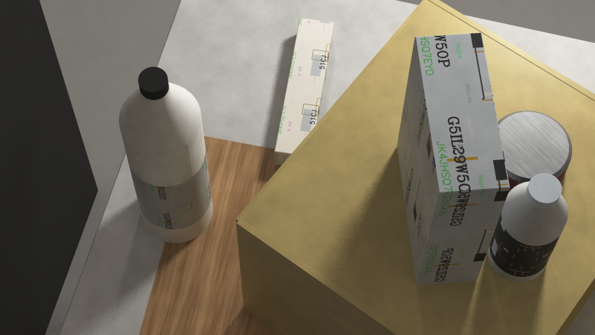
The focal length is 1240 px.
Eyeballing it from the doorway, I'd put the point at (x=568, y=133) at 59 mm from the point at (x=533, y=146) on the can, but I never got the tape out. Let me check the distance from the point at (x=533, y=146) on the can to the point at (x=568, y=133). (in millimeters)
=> roughly 67mm
